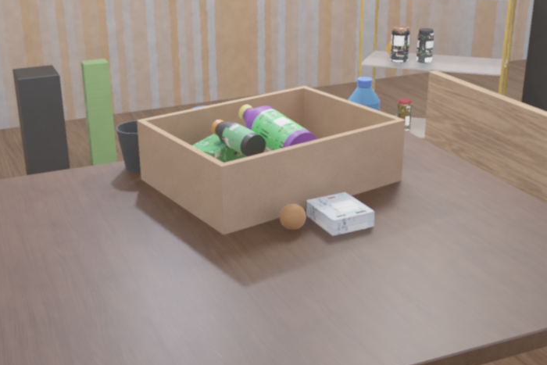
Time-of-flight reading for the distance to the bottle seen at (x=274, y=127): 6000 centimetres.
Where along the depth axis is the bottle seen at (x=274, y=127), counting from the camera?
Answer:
That 6000 centimetres doesn't fit this picture. I'd estimate 134 centimetres.
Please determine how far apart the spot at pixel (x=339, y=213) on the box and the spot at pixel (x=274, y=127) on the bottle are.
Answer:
20 centimetres
